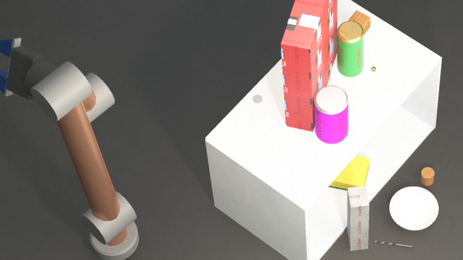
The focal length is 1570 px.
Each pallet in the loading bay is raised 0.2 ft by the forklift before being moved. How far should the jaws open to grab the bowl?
0.3 ft
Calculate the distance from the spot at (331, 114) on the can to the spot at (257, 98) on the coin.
0.7 ft
